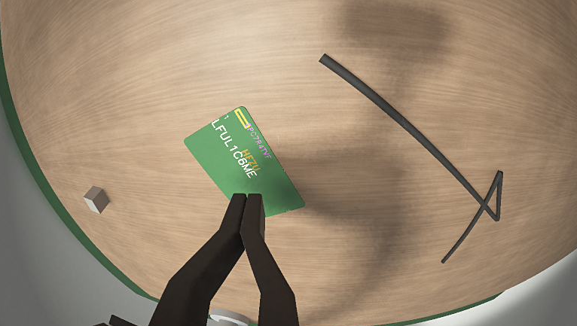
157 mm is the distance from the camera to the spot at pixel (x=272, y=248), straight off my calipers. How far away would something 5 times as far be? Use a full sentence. That would be 785 mm.
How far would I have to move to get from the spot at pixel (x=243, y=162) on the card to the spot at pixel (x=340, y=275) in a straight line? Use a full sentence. The segment joining the spot at pixel (x=243, y=162) on the card and the spot at pixel (x=340, y=275) has a length of 142 mm.
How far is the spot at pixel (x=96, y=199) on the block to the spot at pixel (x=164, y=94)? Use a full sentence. Taking depth into account, the spot at pixel (x=96, y=199) on the block and the spot at pixel (x=164, y=94) are 140 mm apart.
